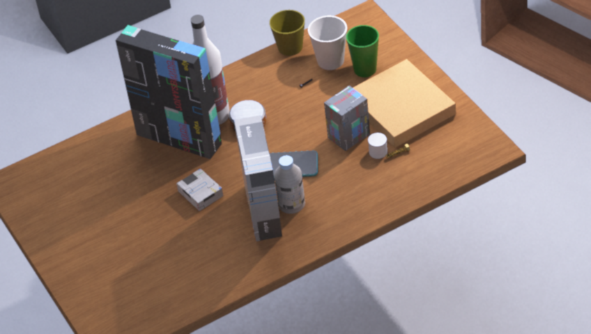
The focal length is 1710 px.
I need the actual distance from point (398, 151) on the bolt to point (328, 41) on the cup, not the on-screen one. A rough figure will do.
0.3 m
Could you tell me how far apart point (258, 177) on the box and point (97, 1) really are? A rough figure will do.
1.7 m
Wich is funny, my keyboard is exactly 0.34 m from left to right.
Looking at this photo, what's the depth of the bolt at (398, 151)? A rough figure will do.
3.9 m
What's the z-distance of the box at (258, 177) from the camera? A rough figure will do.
3.6 m
